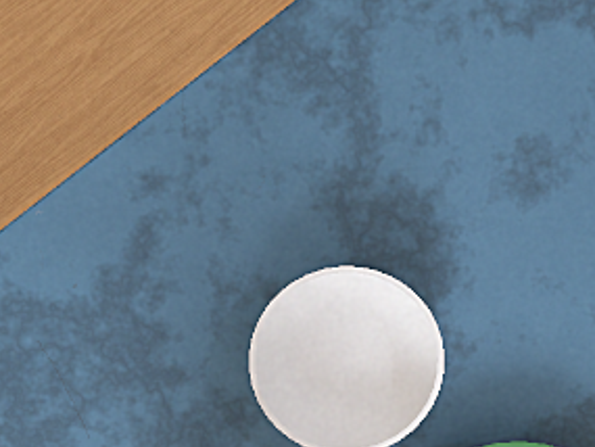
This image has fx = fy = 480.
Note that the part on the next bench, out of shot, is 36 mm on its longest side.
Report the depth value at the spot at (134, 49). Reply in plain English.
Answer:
The distance from the camera to the spot at (134, 49) is 976 mm.
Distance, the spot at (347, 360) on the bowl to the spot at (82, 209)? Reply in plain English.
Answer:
The vector from the spot at (347, 360) on the bowl to the spot at (82, 209) has a length of 158 mm.
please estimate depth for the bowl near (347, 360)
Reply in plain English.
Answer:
The z-distance from the camera to the bowl near (347, 360) is 252 mm.
